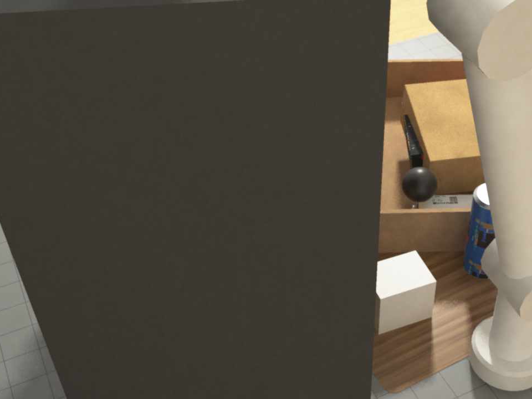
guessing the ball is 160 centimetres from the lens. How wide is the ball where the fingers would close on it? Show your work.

Distance from the camera: about 111.2 cm
Edge pixels: (402, 184), (436, 184)
Apparent span = 436 - 402 = 34 px
Focal length: about 810 px
Actual span = distance from the camera * apparent span / focal length = 111.2 * 34 / 810 = 4.7 cm
